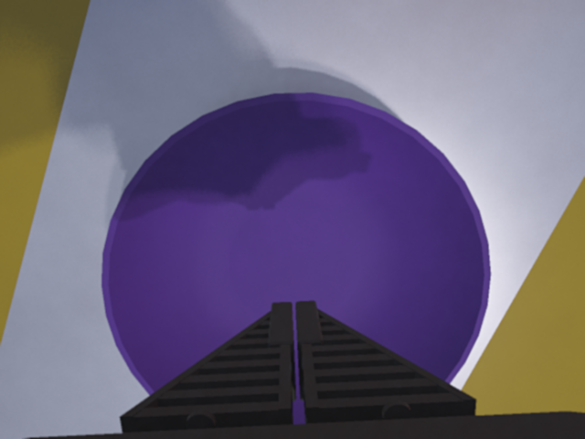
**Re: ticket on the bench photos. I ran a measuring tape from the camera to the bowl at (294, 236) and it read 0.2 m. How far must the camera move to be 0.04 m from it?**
0.16 m.

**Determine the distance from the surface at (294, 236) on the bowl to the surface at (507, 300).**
0.124 m.

